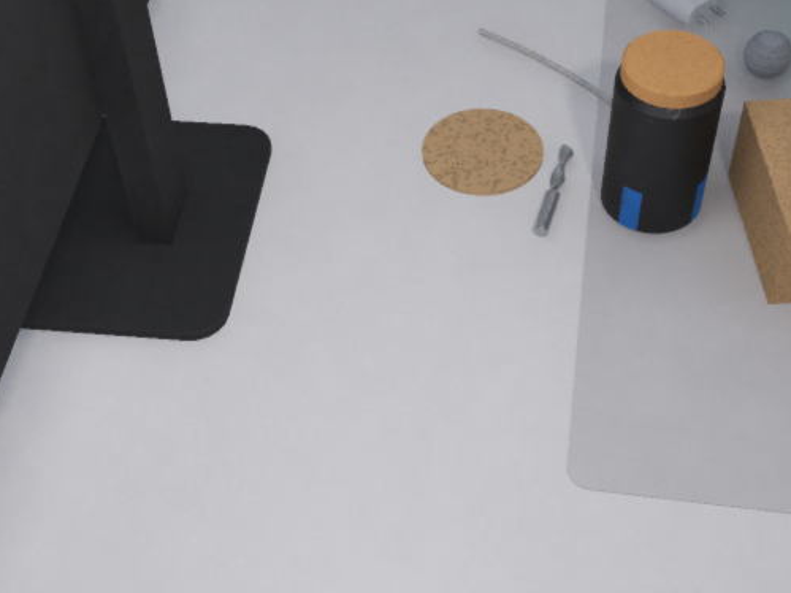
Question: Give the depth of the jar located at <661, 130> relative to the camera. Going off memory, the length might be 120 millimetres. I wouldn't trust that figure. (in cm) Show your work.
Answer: True span: about 14.8 cm
Endpoints: (641, 230), (680, 31)
Apparent span = sqrt((680 - 641)^2 + (230 - 31)^2) = 203 px
Focal length: about 1290 px
Depth = focal length * true span / apparent span = 1290 * 14.8 / 203 = 94.0 cm
